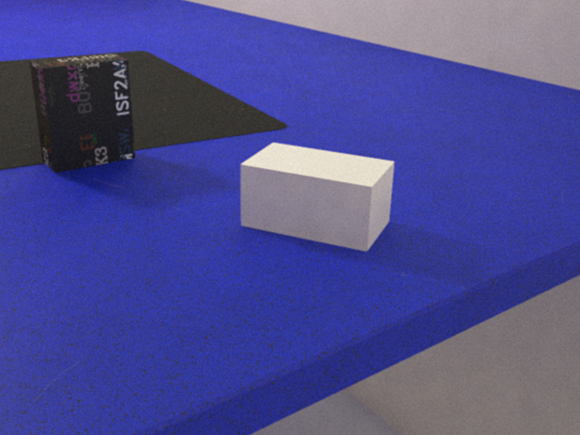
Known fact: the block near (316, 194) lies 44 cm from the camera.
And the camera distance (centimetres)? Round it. 44
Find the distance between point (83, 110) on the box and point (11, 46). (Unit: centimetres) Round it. 58
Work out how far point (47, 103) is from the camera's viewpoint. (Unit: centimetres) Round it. 53
